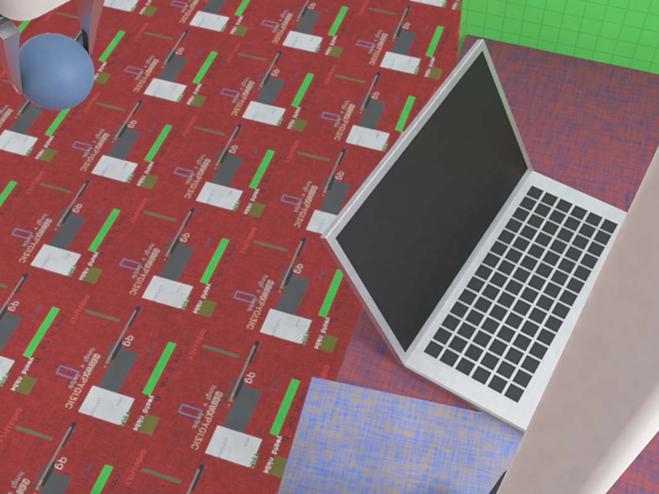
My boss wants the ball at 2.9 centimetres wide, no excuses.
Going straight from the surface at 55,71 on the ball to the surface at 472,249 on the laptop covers 50.4 centimetres.
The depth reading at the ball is 59.4 centimetres.
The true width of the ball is 5.1 centimetres.
